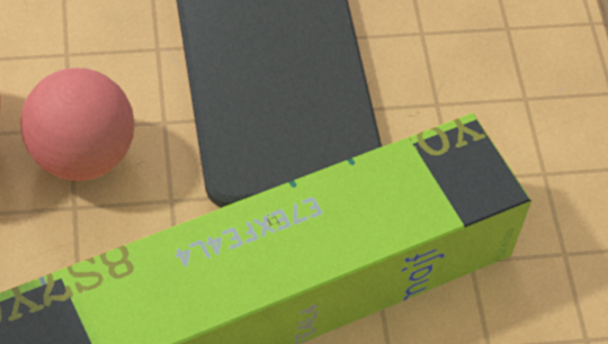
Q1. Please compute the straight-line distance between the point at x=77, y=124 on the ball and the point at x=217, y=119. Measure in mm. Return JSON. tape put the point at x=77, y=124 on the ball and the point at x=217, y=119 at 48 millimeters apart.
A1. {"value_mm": 48}

